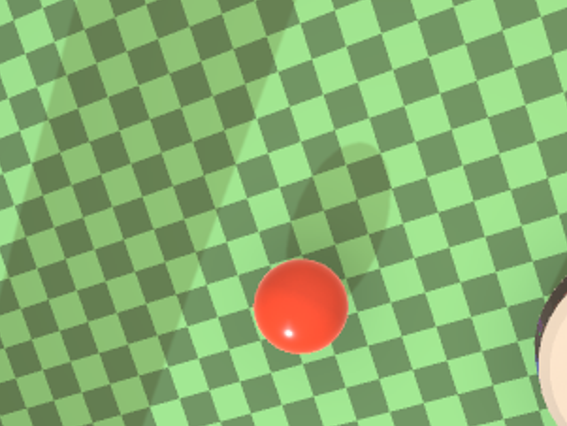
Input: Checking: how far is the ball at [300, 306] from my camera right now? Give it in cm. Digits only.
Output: 30.5
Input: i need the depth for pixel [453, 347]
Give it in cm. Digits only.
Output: 33
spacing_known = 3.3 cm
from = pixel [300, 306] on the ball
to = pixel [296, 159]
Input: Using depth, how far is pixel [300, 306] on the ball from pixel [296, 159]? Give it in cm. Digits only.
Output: 3.3
